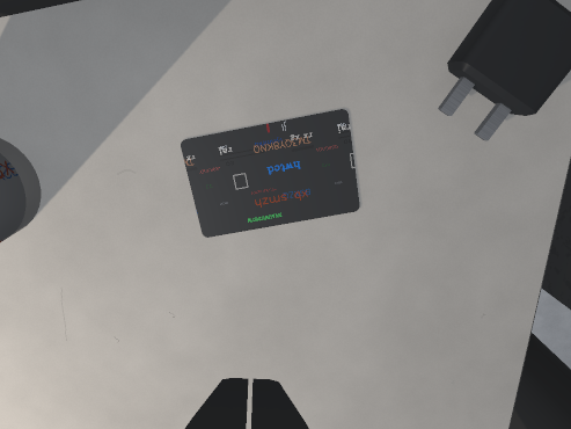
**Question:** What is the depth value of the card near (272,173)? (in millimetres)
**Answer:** 218

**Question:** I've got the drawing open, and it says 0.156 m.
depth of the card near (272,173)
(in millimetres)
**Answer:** 156

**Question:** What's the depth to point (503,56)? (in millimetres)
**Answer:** 134

